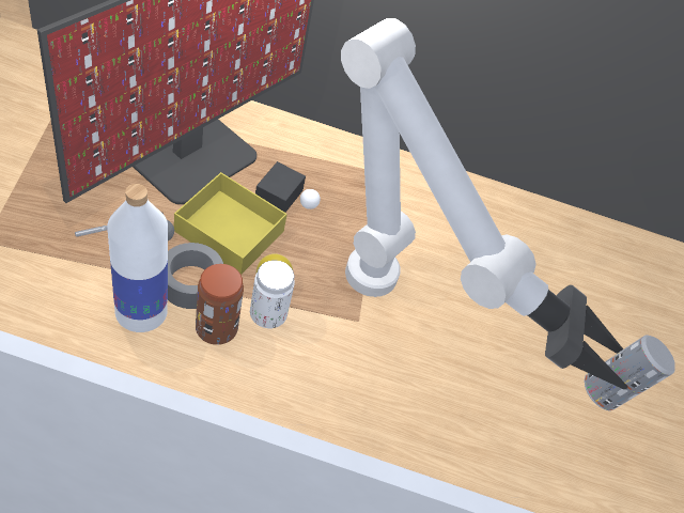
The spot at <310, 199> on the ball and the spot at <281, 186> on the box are 6.1cm apart.
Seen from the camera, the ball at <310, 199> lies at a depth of 153.4cm.
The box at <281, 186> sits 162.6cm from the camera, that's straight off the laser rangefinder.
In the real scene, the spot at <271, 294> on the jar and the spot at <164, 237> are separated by 23cm, point to point.
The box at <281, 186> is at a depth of 162.6cm.
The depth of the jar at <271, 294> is 138.4cm.
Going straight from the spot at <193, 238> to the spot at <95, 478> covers 61.2cm.
